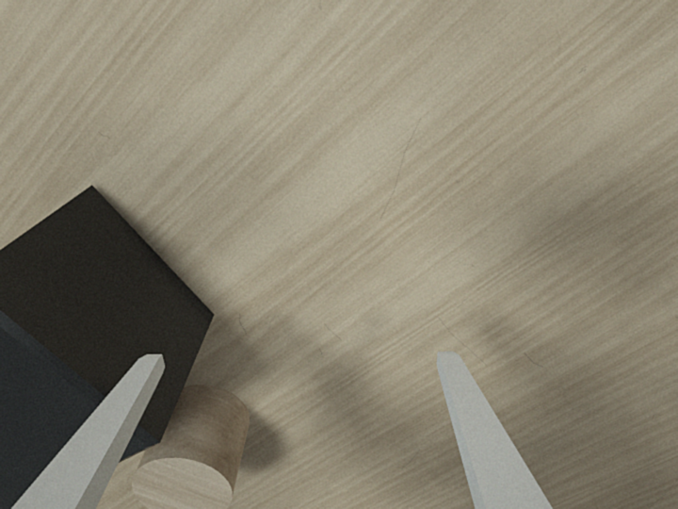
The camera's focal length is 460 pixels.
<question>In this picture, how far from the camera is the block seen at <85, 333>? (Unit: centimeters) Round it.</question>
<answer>10 centimeters</answer>
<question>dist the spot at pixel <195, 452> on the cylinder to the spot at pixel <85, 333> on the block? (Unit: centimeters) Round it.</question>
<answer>6 centimeters</answer>
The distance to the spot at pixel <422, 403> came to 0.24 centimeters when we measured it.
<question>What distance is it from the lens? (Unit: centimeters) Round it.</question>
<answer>0.24 centimeters can't be right. It looks like about 16 centimeters.</answer>
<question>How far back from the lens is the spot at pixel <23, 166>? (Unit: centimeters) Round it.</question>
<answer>12 centimeters</answer>
